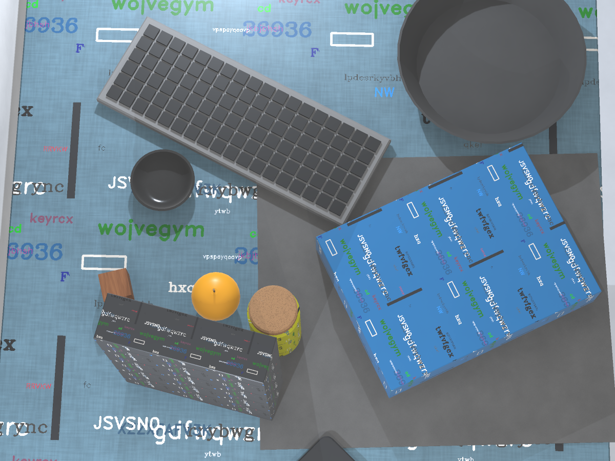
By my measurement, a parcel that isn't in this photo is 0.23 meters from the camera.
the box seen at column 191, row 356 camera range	1.56 meters
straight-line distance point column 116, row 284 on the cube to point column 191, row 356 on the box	0.31 meters
